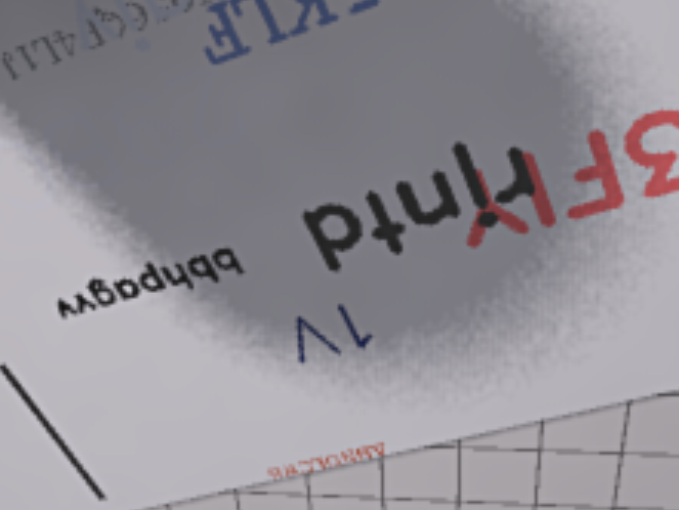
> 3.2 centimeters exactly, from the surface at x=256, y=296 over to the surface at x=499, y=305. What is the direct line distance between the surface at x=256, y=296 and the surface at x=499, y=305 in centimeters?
3.2 centimeters, going by the figure you gave.
